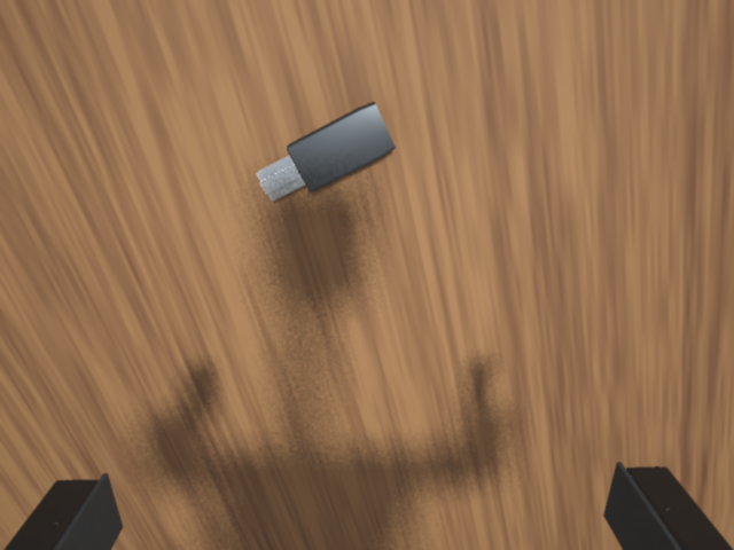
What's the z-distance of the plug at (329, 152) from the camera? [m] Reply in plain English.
It's roughly 0.16 m from the lens.

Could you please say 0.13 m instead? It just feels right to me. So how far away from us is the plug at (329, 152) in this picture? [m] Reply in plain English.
Estimated at 0.16 m.

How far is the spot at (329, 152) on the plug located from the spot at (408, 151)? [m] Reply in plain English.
The distance is about 0.03 m.

